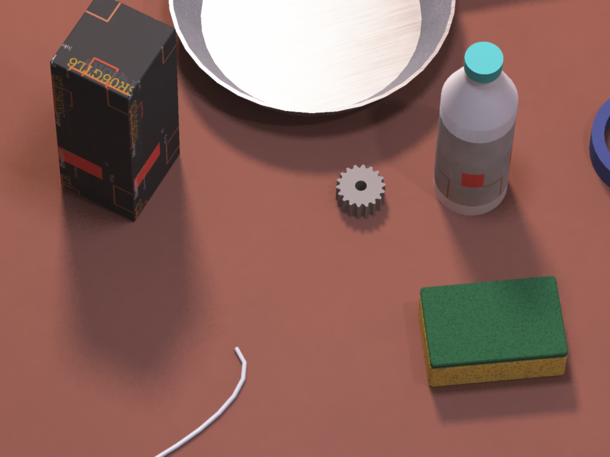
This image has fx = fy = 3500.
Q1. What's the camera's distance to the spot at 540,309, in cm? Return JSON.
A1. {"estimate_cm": 278}

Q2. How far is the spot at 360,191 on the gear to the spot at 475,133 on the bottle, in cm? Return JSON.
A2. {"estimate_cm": 14}

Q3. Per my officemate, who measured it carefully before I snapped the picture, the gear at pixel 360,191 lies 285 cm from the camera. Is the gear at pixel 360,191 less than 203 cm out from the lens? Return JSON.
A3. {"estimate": false}

